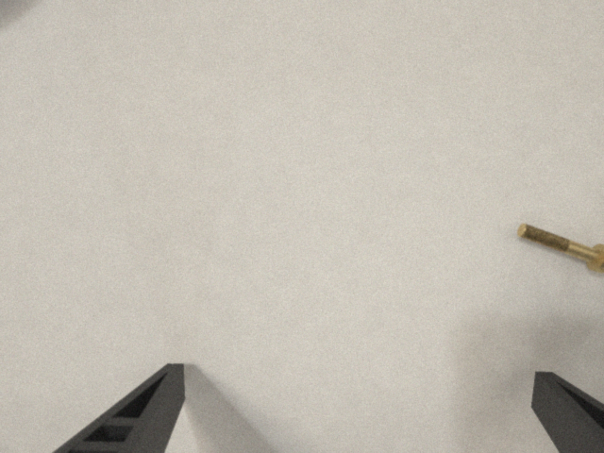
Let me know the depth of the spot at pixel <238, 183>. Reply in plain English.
That's 107 mm.
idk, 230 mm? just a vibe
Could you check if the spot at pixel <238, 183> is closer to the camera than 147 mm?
yes
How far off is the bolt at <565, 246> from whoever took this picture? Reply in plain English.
106 mm.
